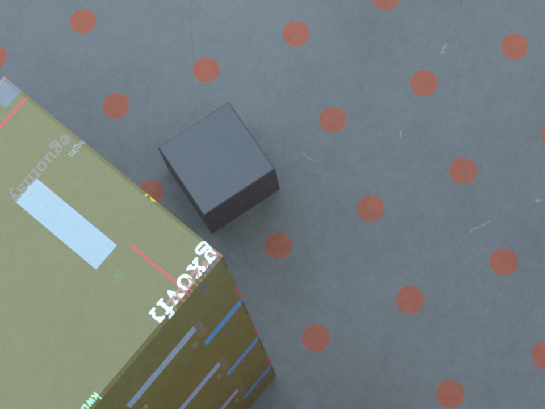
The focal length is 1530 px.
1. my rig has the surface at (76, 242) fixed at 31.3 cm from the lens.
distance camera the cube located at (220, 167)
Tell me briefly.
49.7 cm from the camera.
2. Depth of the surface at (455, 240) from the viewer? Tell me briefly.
That's 51.6 cm.
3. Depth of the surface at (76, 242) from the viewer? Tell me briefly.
31.3 cm, going by the figure you gave.
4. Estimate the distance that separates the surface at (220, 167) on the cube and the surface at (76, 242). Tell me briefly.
I get 18.7 cm.
